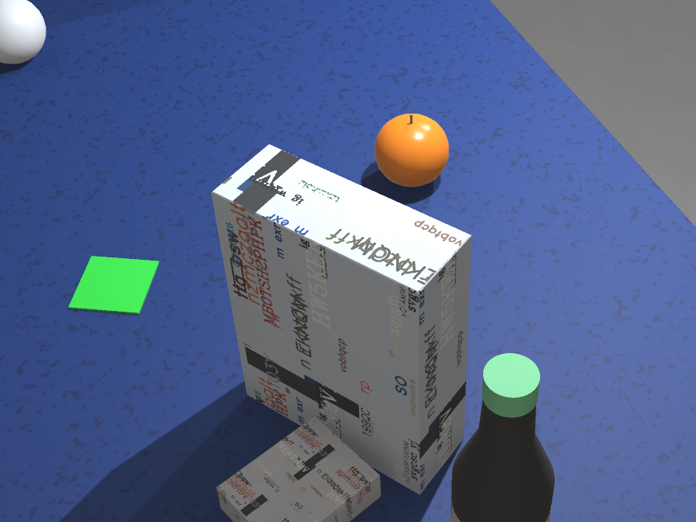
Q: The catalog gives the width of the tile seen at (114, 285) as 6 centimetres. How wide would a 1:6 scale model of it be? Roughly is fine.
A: 1 centimetre
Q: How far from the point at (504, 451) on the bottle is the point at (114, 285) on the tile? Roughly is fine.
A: 46 centimetres
